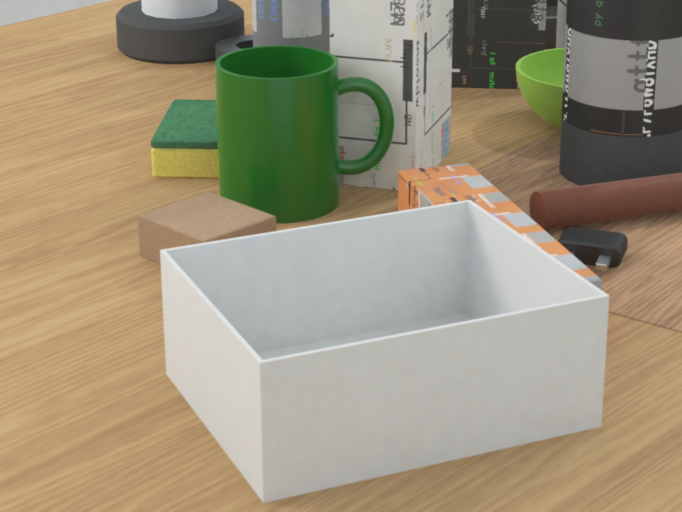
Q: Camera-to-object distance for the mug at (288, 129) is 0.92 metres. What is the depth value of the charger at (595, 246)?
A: approximately 0.874 metres
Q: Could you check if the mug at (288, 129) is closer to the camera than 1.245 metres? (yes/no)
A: yes
